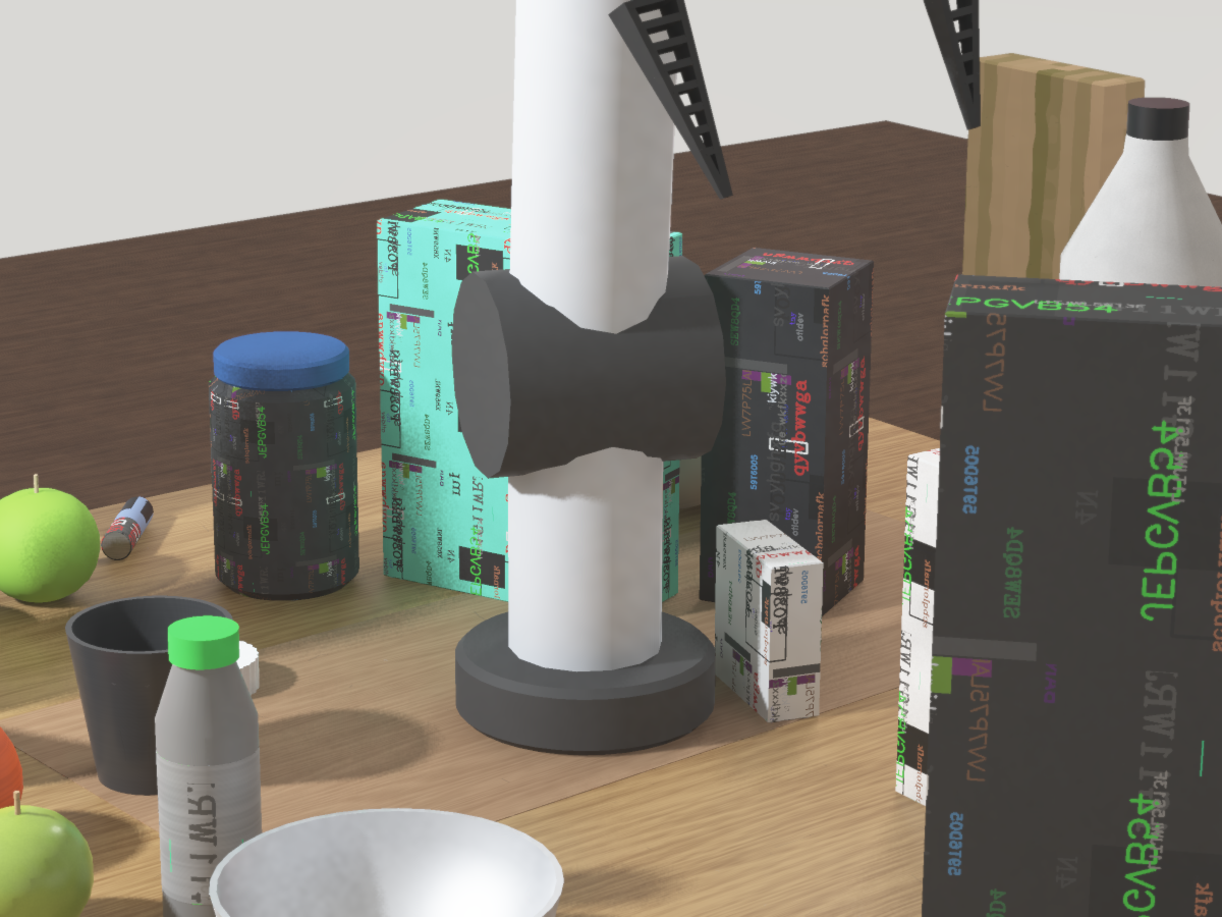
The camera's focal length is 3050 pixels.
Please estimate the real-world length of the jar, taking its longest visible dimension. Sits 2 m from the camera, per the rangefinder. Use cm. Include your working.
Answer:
Distance ≈ 200.0 cm, as given
Edge pixels: (281, 331), (286, 600)
Size in pixels = √((286 - 281)² + (600 - 331)²) = 269 px
True size = distance · size in pixels / focal length = 200.0 · 269 / 3050 = 17.6 cm
